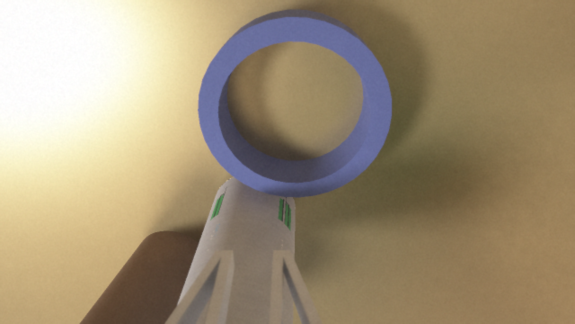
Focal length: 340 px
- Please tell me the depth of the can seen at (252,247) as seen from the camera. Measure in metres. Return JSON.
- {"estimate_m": 0.159}
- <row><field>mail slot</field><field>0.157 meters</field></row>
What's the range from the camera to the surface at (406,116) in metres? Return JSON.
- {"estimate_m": 0.193}
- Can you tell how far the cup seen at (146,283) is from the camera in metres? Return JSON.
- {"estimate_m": 0.199}
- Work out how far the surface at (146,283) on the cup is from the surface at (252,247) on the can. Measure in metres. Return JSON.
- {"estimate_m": 0.083}
